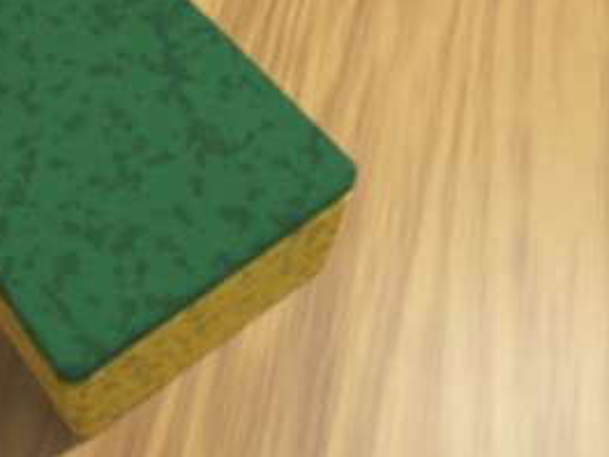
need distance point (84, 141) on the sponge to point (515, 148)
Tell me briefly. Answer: A string stretched from point (84, 141) on the sponge to point (515, 148) would measure 10.5 cm.
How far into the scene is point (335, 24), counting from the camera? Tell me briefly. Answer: Seen from the camera, point (335, 24) lies at a depth of 23.8 cm.
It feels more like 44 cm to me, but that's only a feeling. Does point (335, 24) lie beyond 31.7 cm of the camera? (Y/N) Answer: N
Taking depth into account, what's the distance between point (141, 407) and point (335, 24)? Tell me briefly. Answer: Measured in 3D, the distance from point (141, 407) to point (335, 24) is 10.8 cm.
